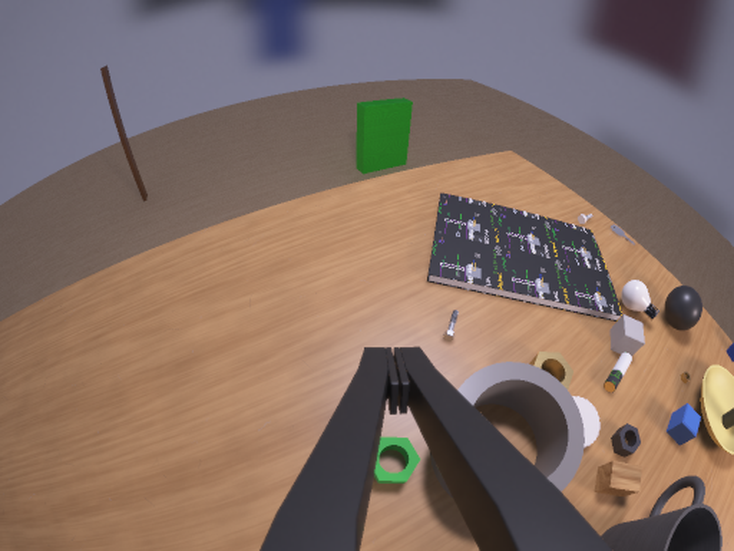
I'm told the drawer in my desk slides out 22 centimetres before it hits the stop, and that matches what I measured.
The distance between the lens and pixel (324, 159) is 235.4 centimetres.
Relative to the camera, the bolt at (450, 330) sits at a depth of 27.6 centimetres.
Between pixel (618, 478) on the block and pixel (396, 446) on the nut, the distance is 18.7 centimetres.
